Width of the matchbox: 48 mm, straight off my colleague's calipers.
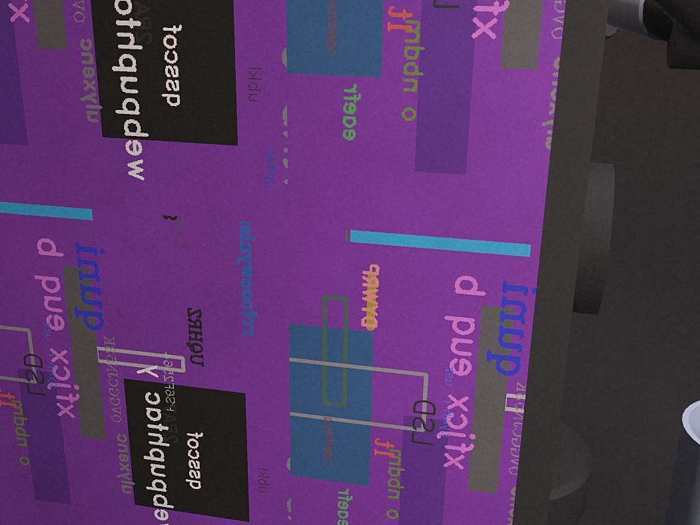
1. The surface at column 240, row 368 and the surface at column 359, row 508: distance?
53 mm
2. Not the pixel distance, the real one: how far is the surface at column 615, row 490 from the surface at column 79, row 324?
436 mm
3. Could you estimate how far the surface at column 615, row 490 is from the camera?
589 mm
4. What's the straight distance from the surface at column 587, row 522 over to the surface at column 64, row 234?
419 mm
